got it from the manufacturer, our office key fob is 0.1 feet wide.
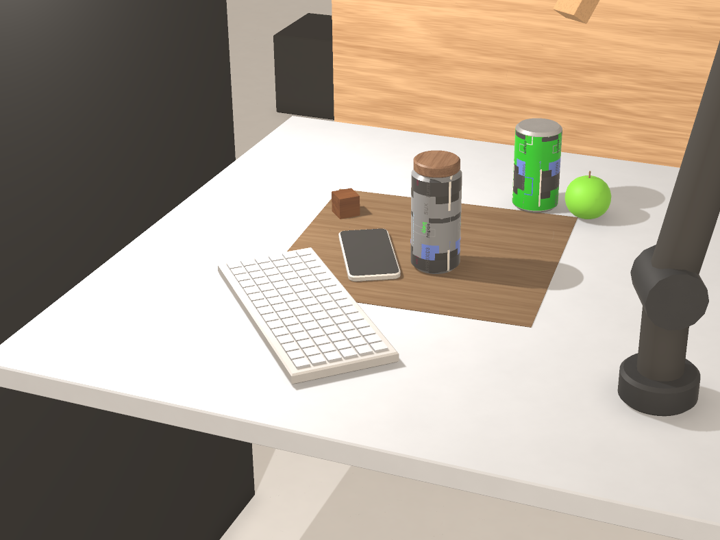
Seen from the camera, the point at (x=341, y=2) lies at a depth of 7.8 feet.
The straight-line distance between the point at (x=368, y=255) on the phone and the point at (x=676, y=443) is 1.8 feet.
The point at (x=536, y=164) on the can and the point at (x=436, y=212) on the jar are 0.8 feet apart.
